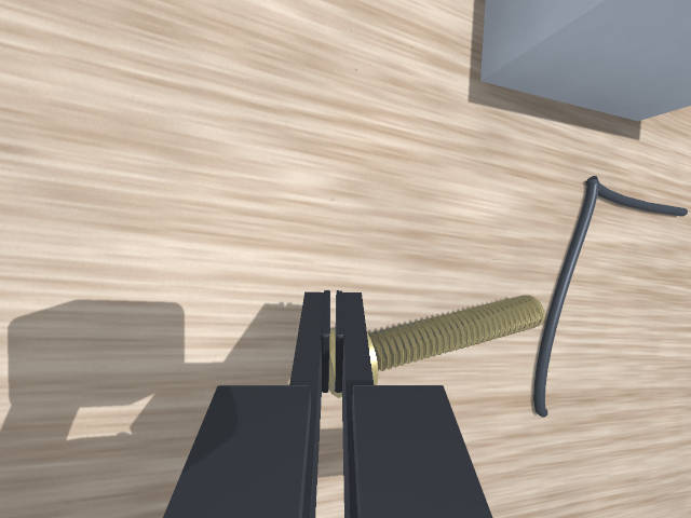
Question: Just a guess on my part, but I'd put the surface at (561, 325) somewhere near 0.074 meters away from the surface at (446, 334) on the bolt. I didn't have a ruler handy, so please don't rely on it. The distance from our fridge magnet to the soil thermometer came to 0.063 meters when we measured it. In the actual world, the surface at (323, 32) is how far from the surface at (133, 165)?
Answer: 0.087 meters

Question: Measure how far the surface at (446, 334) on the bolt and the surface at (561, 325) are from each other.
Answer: 0.093 meters

